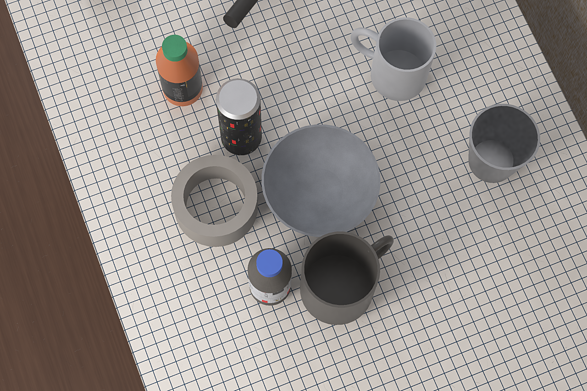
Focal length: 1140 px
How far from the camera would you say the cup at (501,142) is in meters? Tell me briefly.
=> Relative to the camera, the cup at (501,142) sits at a depth of 1.48 m.
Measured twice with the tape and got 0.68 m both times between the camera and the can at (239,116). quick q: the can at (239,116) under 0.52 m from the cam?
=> Nope
